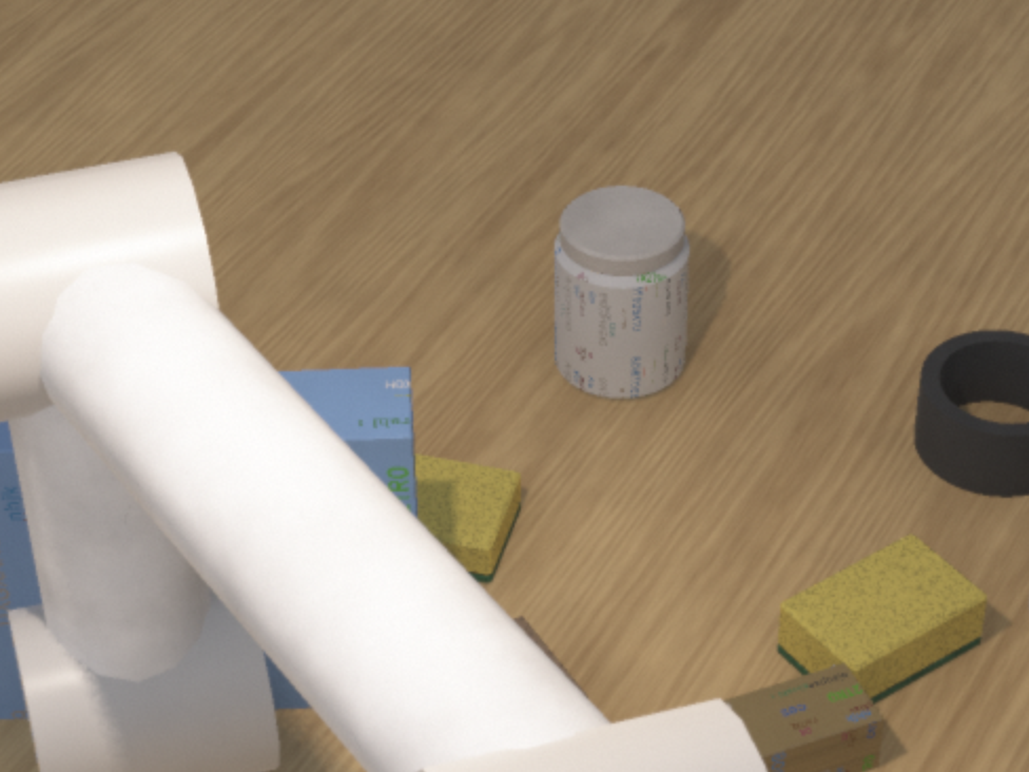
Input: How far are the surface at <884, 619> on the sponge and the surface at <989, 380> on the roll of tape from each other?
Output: About 24 centimetres
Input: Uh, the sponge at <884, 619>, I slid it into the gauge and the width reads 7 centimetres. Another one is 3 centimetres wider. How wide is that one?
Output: 10 centimetres
